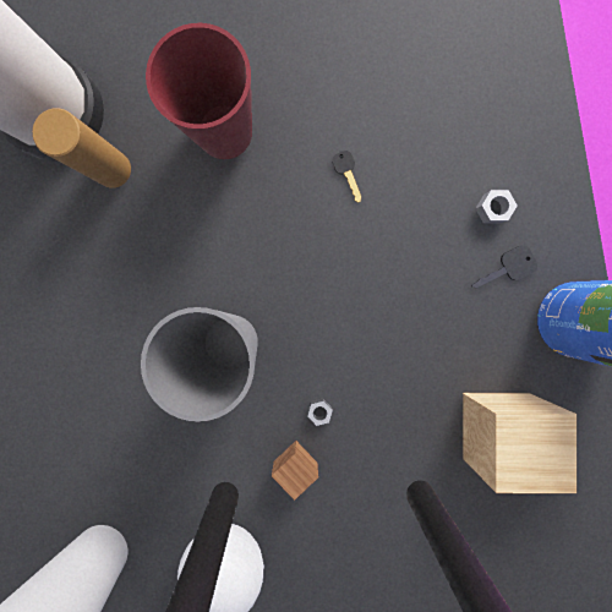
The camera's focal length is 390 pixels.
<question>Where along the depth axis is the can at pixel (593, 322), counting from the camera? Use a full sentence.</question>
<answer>In camera coordinates, the can at pixel (593, 322) has a depth of 28.1 cm.</answer>
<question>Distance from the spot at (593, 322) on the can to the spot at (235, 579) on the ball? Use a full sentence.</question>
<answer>In the real scene, the spot at (235, 579) on the ball and the spot at (593, 322) on the can are separated by 32.1 cm, point to point.</answer>
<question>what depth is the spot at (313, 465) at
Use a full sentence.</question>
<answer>Relative to the camera, the spot at (313, 465) sits at a depth of 33.8 cm.</answer>
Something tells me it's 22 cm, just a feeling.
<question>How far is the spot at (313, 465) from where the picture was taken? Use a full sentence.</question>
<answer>Seen from the camera, the spot at (313, 465) lies at a depth of 33.8 cm.</answer>
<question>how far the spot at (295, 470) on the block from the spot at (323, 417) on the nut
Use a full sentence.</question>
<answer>Between the spot at (295, 470) on the block and the spot at (323, 417) on the nut, the distance is 4.9 cm.</answer>
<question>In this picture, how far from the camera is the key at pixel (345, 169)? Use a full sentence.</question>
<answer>The z-distance from the camera to the key at pixel (345, 169) is 34.1 cm.</answer>
